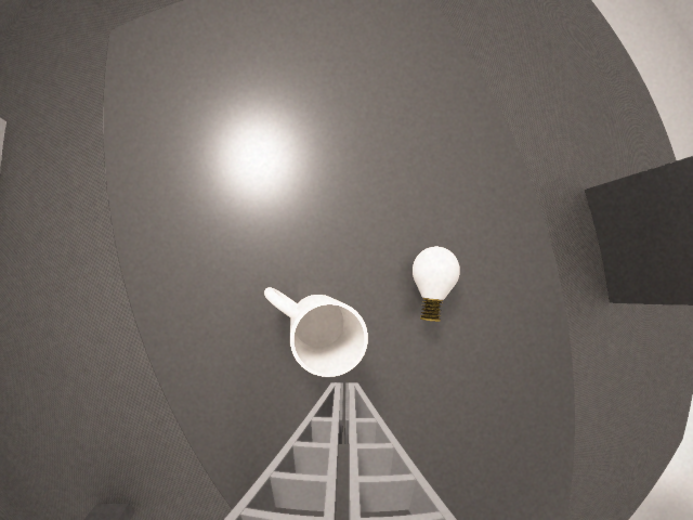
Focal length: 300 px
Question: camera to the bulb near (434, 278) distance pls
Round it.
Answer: 32 centimetres or so.

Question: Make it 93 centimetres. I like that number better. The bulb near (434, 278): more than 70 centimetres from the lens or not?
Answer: No.

